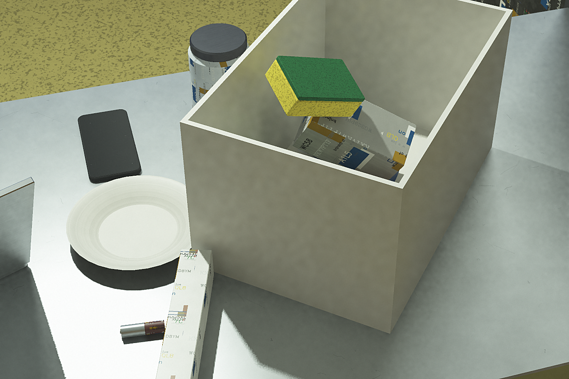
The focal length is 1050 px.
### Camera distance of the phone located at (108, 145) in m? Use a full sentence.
Along the camera's viewing axis, the phone located at (108, 145) is 1.458 m out.

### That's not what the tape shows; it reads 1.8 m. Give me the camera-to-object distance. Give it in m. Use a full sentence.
The phone located at (108, 145) has a depth from the camera of 1.8 m.

